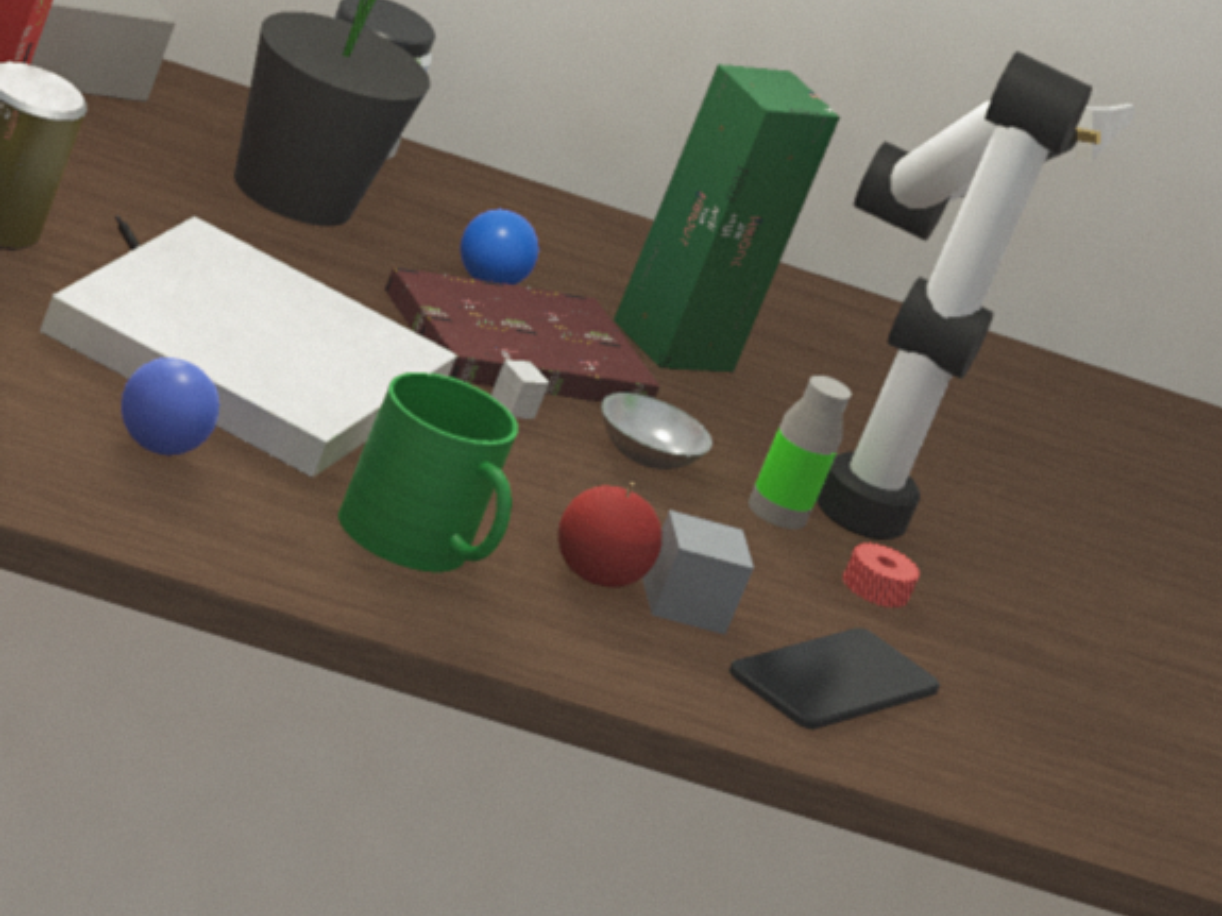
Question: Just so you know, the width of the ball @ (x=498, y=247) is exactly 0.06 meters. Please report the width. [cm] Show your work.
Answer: Real span ≈ 6.0 cm (given)
So the width is 6.0 cm.
